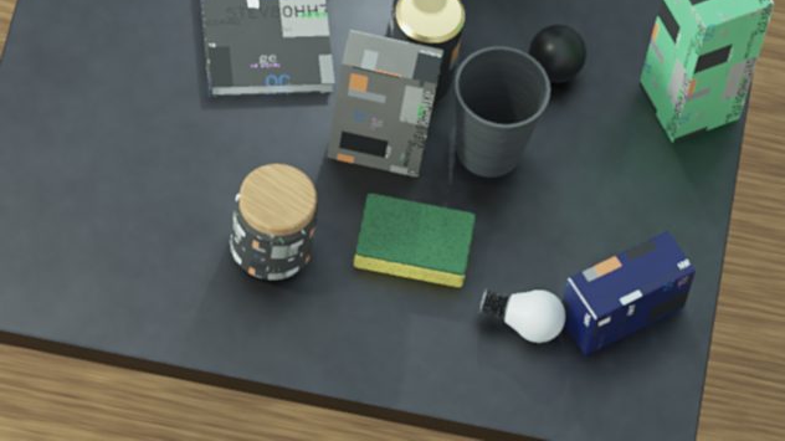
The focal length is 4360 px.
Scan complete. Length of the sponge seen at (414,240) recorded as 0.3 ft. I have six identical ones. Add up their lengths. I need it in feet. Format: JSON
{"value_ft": 1.8}
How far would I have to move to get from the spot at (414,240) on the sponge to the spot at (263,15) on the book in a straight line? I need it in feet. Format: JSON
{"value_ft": 0.8}
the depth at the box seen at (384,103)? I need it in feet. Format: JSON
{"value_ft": 11.8}
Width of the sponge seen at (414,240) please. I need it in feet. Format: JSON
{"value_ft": 0.2}
